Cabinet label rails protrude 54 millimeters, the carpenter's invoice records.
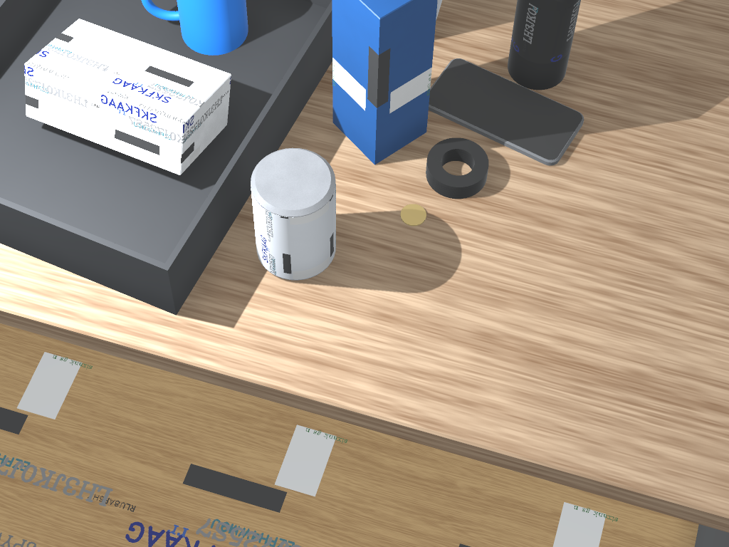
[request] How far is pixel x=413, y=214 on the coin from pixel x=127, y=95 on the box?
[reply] 288 millimeters
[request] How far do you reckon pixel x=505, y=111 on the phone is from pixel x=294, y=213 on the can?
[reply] 297 millimeters
